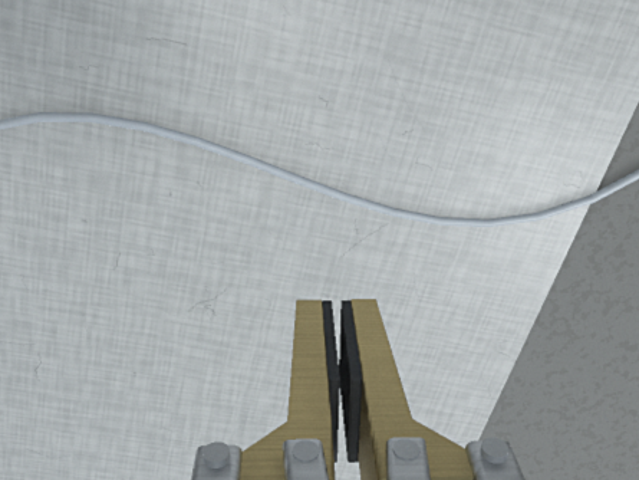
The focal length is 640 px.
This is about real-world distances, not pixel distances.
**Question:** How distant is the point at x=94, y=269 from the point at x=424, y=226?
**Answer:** Roughly 5.1 in.

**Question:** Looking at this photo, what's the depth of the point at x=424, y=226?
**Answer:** Roughly 9.7 in.

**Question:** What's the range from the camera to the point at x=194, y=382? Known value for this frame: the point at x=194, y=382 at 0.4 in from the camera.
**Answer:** That 0.4 in doesn't fit this picture. I'd estimate 10.8 in.

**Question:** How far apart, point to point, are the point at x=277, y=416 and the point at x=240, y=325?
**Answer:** Roughly 2 in.

